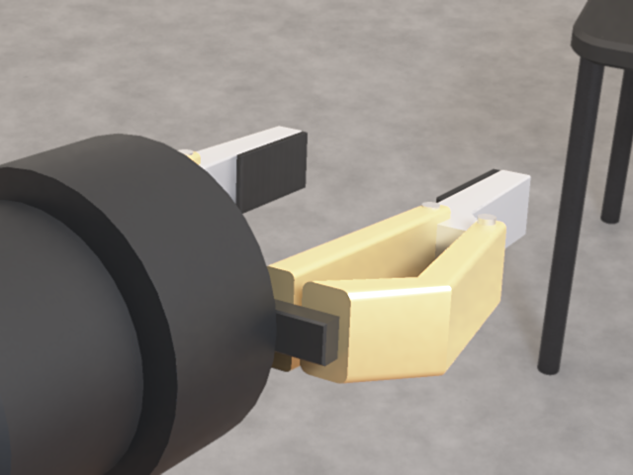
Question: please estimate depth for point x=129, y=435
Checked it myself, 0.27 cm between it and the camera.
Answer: It looks closer to 0.273 meters, so I'd double-check that 0.27 cm.

